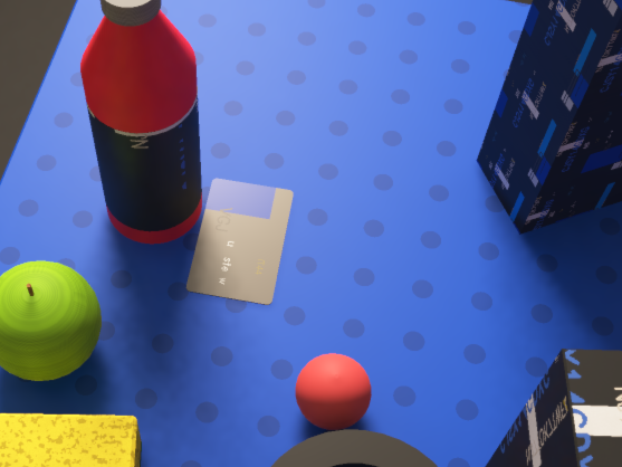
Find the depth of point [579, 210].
That's 676 mm.
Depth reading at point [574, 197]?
Approximately 656 mm.
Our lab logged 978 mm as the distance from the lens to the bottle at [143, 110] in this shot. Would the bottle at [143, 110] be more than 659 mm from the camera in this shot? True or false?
True
